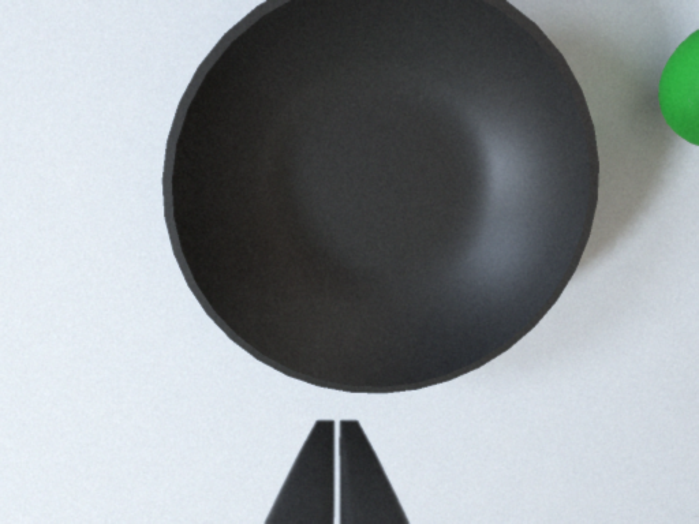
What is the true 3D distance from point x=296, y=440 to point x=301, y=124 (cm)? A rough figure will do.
14 cm.
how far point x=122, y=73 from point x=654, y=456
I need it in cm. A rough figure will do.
28 cm.
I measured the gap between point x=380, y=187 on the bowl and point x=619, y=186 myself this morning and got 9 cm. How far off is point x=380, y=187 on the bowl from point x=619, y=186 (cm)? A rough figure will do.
9 cm.
